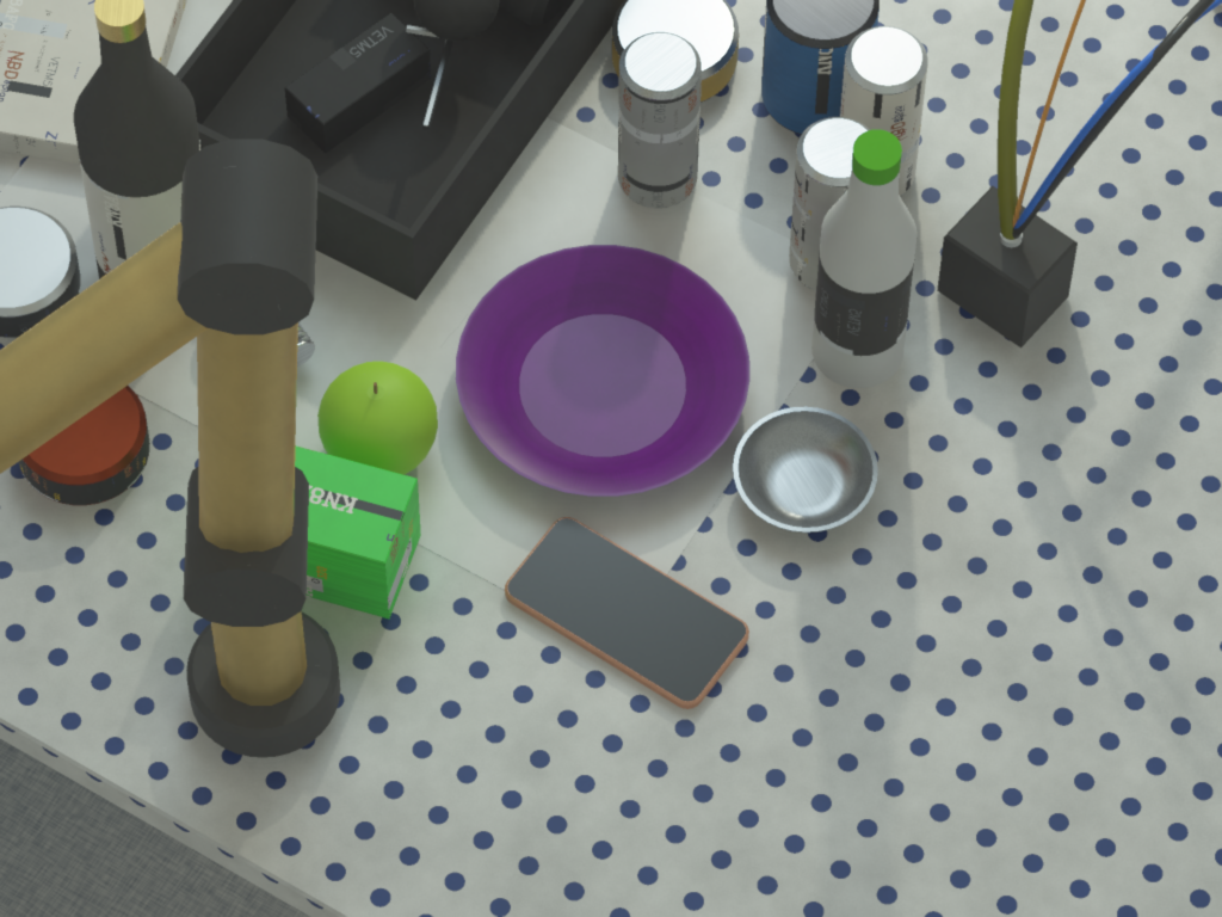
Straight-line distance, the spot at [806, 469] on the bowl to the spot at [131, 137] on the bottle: 0.48 m.
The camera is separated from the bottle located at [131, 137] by 2.9 m.
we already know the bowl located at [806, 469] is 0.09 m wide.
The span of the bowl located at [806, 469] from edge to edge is 0.09 m.
